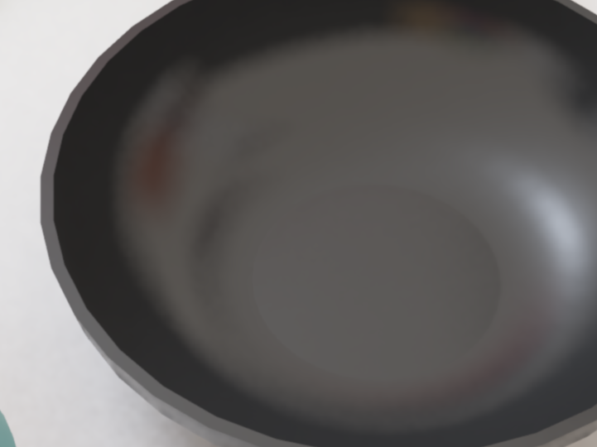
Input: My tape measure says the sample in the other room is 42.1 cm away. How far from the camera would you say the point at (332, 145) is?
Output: 39.4 cm.
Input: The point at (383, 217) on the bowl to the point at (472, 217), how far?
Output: 2.4 cm.
